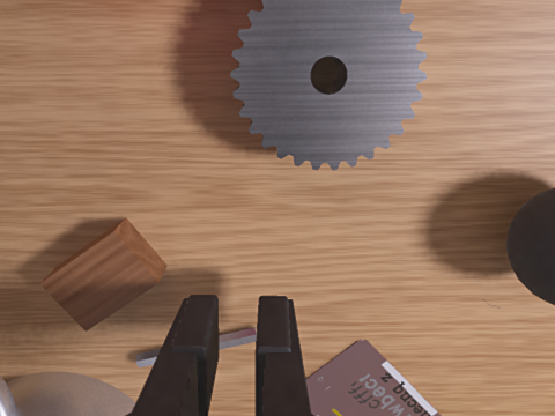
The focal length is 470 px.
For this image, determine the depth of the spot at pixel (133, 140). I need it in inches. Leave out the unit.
6.2
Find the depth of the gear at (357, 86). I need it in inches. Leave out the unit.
5.2
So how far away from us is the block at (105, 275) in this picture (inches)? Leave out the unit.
6.3
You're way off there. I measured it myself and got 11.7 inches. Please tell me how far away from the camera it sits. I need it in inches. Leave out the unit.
11.7
